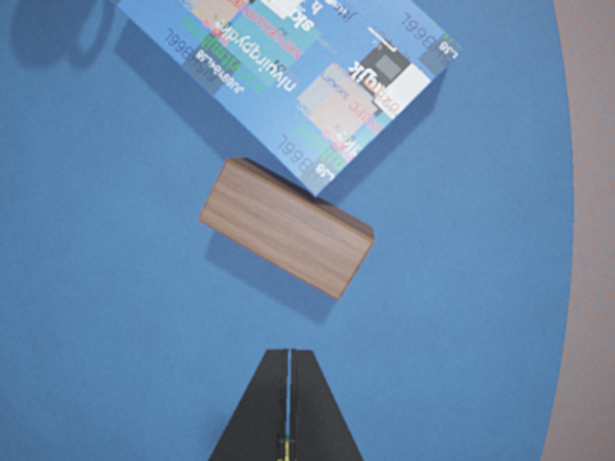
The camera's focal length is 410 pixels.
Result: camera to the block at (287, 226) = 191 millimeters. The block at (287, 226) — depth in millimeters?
It's 191 millimeters away.

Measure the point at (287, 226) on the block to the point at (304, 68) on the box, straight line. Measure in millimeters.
74 millimeters

